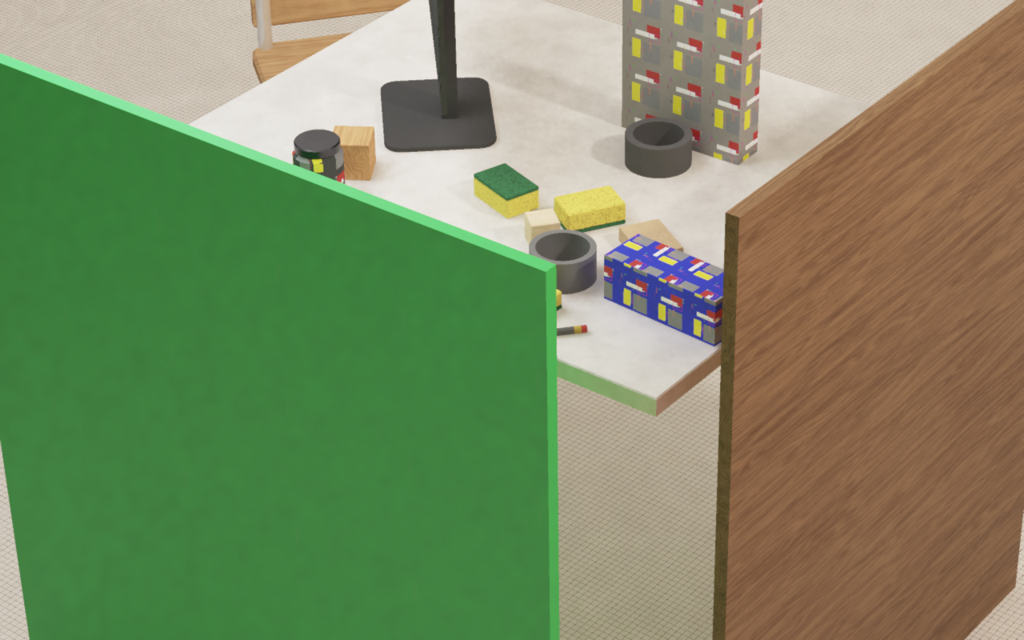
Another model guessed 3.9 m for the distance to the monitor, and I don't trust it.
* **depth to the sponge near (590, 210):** 3.8 m
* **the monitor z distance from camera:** 4.1 m
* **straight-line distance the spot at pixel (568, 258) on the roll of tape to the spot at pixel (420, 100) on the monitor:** 0.5 m
